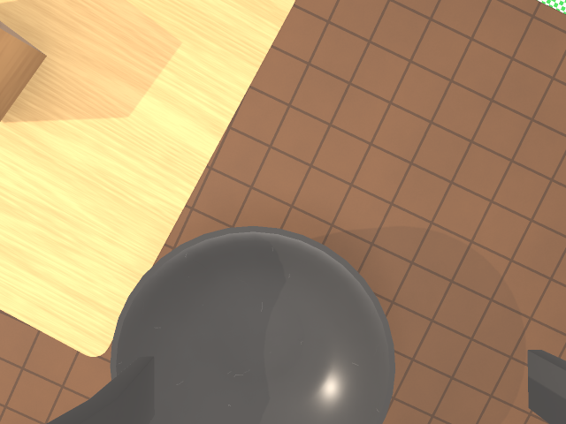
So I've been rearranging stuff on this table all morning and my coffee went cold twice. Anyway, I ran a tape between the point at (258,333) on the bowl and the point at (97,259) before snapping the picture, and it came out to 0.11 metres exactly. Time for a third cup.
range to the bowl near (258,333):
0.225 metres.
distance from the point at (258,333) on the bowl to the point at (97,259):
0.11 metres.
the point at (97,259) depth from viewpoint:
0.227 metres.
